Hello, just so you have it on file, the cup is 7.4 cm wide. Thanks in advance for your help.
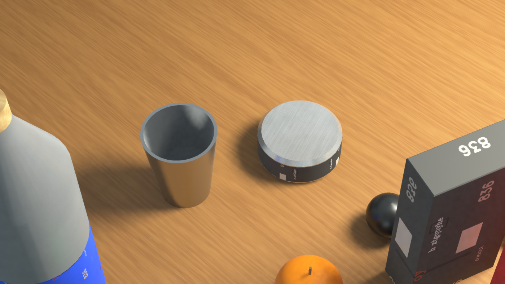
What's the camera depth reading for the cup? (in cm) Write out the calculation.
True size ≈ 7.4 cm (as stated)
Edges: (150, 167), (216, 141)
Size in pixels = sqrt((216 - 150)^2 + (167 - 141)^2) = 71 px
Focal length ≈ 930 px
Depth = focal length * true size / size in pixels = 930 * 7.4 / 71 = 96.9 cm
